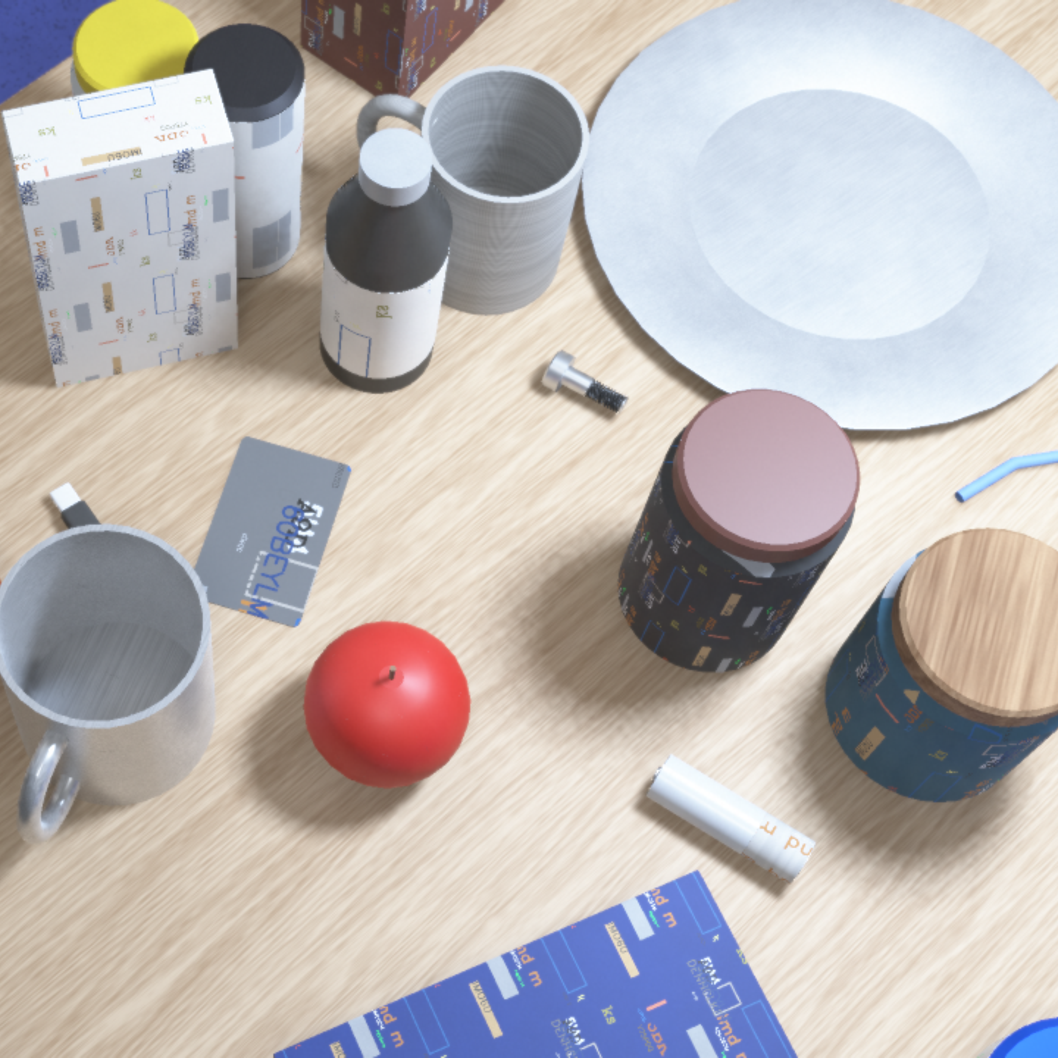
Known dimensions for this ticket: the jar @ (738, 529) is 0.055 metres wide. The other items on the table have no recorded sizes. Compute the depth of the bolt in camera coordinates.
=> The camera is separated from the bolt by 0.692 metres.
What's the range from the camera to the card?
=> The distance from the camera to the card is 0.678 metres.
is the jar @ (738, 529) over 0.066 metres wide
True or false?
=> false
